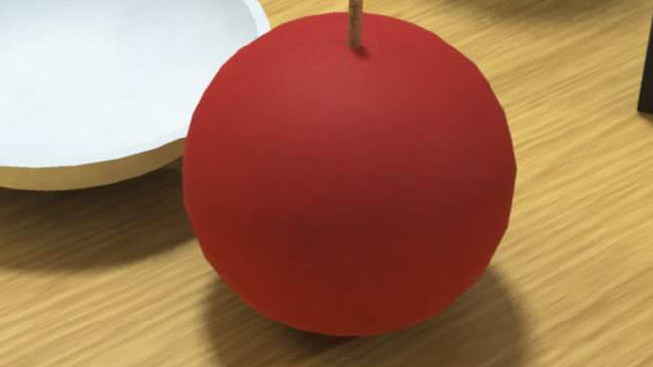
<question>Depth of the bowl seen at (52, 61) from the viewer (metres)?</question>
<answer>0.342m</answer>
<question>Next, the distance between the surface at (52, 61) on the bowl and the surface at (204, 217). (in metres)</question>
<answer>0.109m</answer>
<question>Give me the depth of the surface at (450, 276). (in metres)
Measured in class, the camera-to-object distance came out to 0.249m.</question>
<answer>0.249m</answer>
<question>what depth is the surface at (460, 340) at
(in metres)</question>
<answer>0.274m</answer>
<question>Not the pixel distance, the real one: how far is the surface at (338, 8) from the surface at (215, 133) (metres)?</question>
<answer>0.134m</answer>
